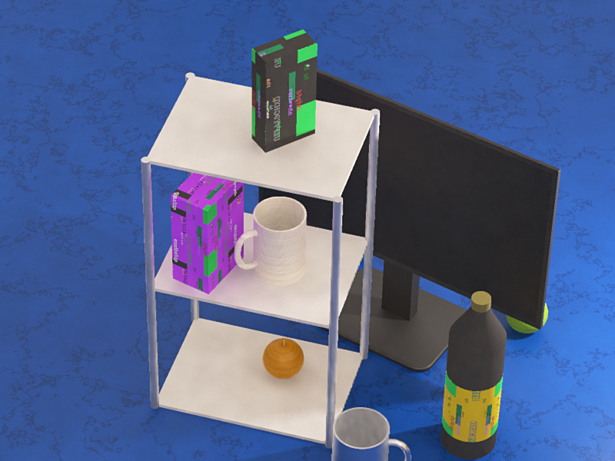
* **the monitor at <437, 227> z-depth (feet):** 12
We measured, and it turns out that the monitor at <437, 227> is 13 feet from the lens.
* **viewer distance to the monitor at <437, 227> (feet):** 13
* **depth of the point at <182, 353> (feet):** 13
